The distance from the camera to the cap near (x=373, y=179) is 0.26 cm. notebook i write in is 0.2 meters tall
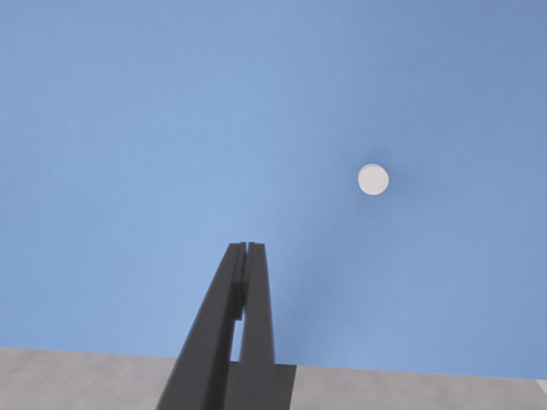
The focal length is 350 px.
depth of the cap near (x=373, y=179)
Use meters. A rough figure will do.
It looks closer to 0.26 meters, so I'd double-check that 0.26 cm.

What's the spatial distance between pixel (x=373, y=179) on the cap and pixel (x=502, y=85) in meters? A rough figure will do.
0.11 meters

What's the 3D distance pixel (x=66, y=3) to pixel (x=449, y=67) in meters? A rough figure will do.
0.31 meters

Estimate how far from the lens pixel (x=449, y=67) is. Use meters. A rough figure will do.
0.25 meters

